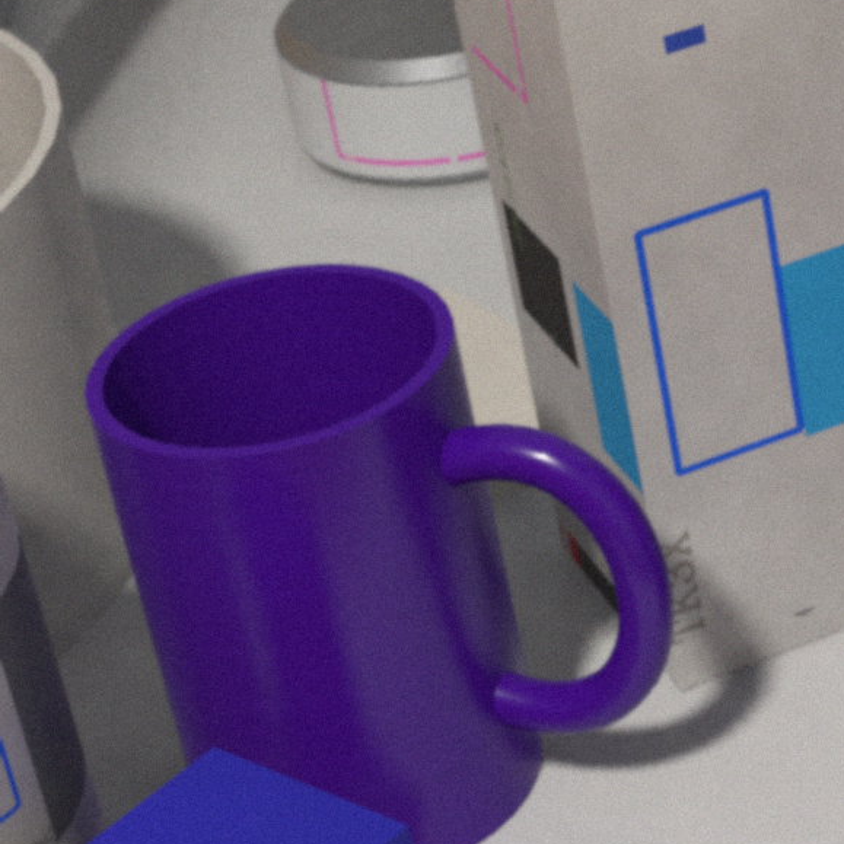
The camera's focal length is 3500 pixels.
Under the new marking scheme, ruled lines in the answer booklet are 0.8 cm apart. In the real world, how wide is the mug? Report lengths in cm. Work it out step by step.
Distance from the camera ≈ 64.0 cm
Endpoints: (136, 320), (538, 775)
Size in the image = √((538 − 136)² + (775 − 320)²) = 607 px
Real size = distance from the camera × size in the image / focal length = 64.0 × 607 / 3500 = 11.1 cm
